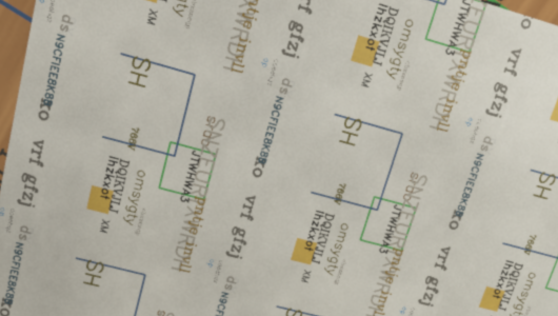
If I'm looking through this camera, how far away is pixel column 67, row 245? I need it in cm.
About 25.9 centimetres from the camera.
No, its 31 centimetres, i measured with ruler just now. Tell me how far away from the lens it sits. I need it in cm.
It's 31 centimetres.
